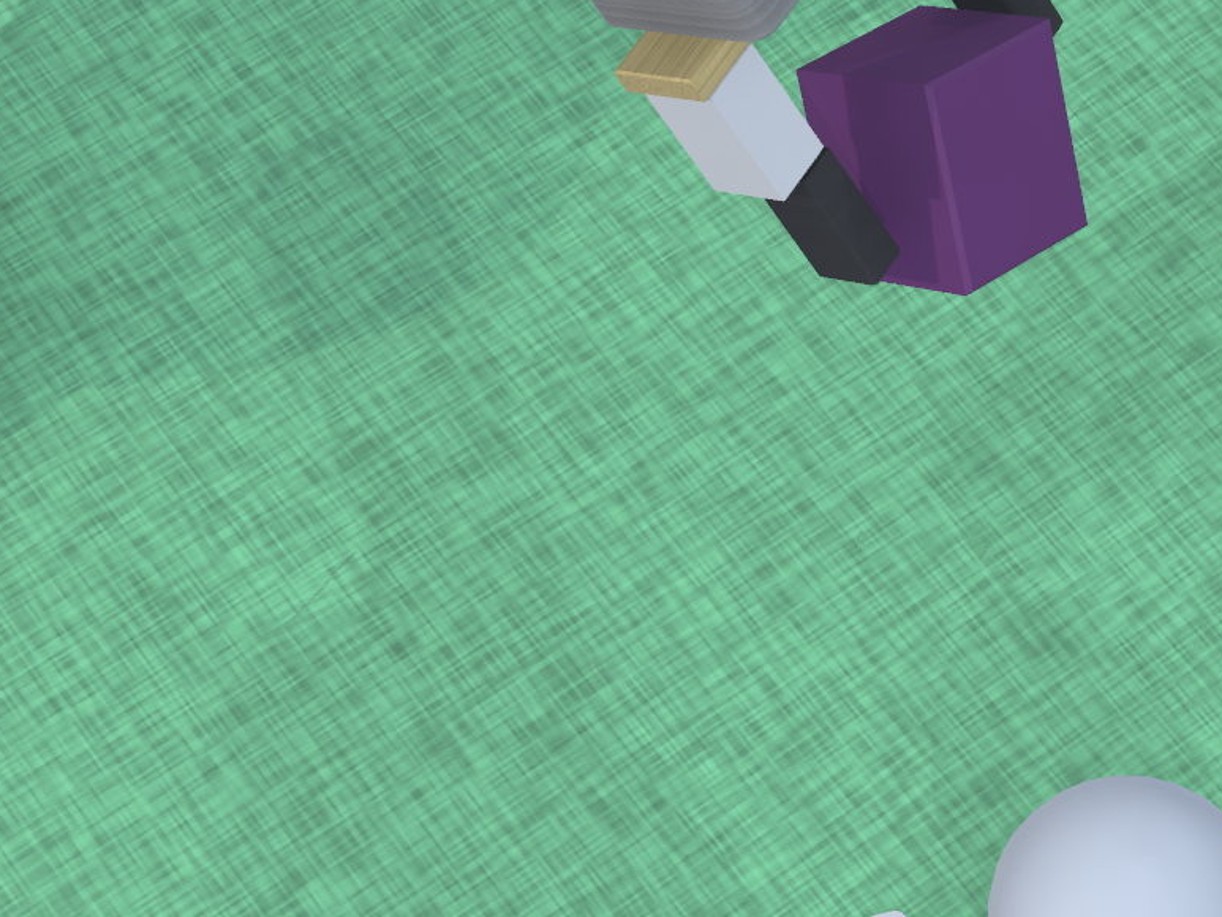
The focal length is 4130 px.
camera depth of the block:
797 millimetres
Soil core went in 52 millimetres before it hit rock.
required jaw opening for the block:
45 millimetres
